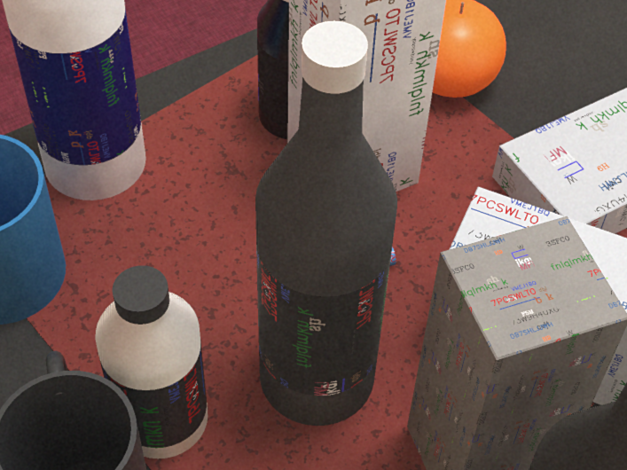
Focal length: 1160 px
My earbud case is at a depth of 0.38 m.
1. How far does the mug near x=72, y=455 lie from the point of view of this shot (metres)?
0.712
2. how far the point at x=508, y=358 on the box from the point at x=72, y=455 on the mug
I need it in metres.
0.296
